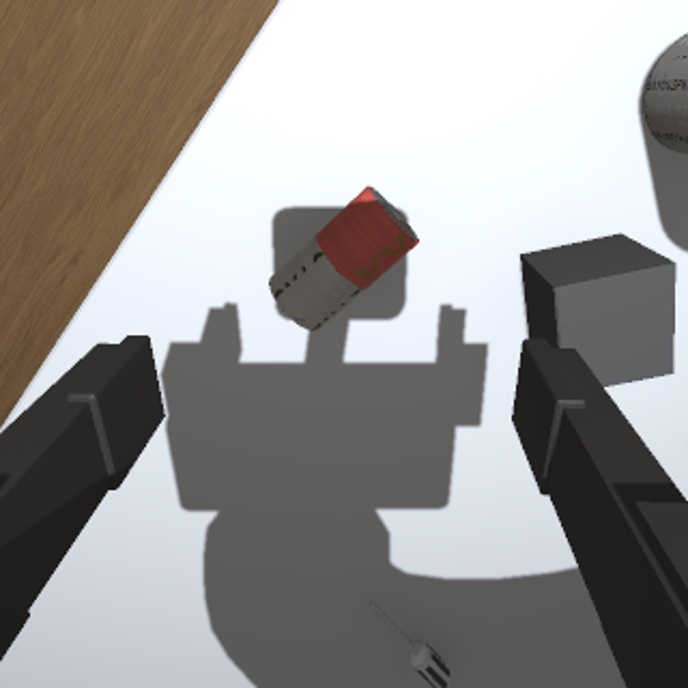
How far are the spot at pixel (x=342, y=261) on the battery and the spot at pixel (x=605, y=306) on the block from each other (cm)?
It's about 10.9 cm.

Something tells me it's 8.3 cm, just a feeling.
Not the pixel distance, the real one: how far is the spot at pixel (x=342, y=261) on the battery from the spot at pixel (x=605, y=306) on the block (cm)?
About 10.9 cm.

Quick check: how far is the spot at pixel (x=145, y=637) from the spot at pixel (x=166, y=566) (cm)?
They're about 7.1 cm apart.

